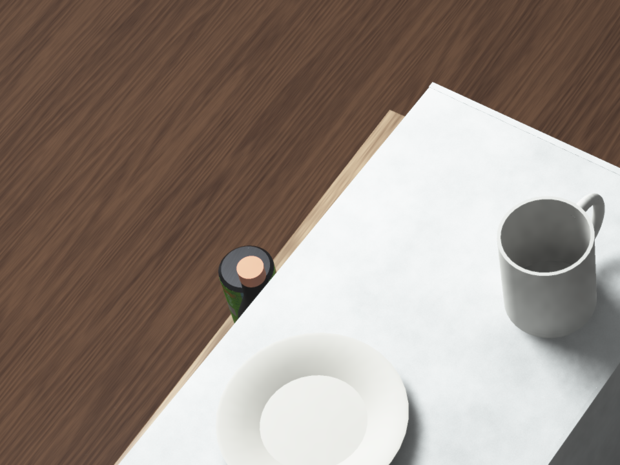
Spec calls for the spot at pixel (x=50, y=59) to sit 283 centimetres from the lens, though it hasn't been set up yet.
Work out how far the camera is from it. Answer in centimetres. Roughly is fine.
352 centimetres
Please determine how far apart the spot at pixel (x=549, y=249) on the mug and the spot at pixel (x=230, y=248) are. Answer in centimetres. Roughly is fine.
166 centimetres
